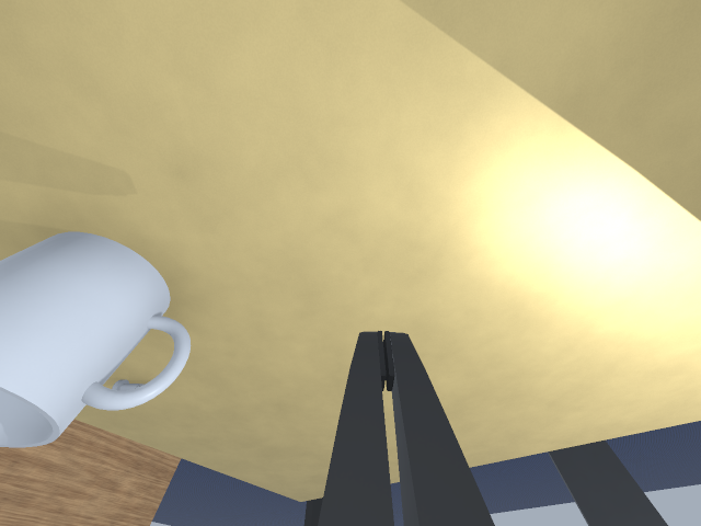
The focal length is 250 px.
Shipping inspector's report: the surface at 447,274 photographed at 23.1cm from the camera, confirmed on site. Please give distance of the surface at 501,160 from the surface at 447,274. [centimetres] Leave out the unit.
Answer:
10.2
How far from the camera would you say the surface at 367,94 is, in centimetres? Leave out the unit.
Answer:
15.3
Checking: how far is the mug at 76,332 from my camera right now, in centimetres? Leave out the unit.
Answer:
16.2
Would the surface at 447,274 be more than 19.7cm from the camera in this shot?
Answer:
Yes.
